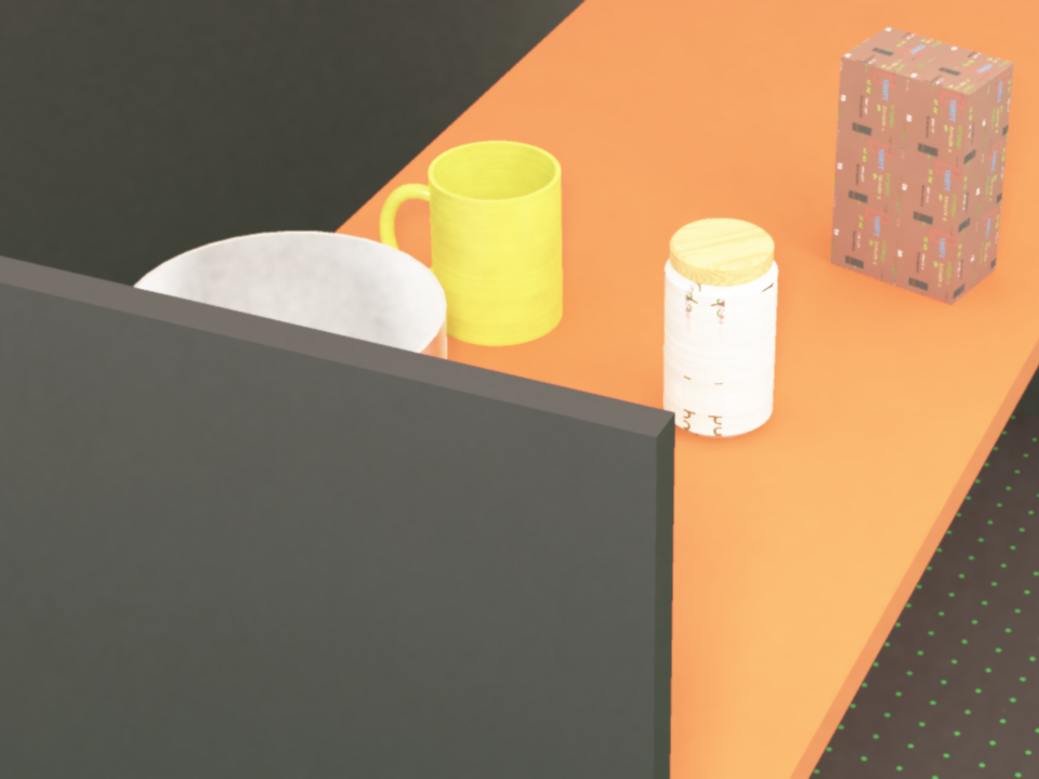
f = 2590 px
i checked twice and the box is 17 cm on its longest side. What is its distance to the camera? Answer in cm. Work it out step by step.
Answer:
Physical size ~ 17.0 cm (as stated)
Edges: (906, 289), (929, 38)
Apparent size = sqrt((929 - 906)**2 + (289 - 38)**2) = 252 px
Distance from the camera = focal length * physical size / apparent size = 2590 * 17.0 / 252 = 174.7 cm
